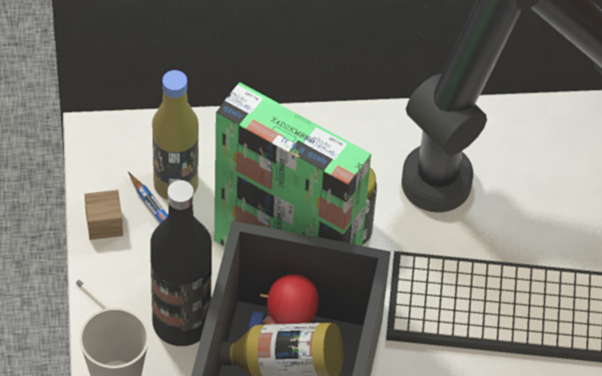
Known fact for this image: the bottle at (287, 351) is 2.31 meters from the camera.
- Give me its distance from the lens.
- 2.31 meters
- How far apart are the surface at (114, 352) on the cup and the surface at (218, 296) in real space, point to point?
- roughly 0.15 meters
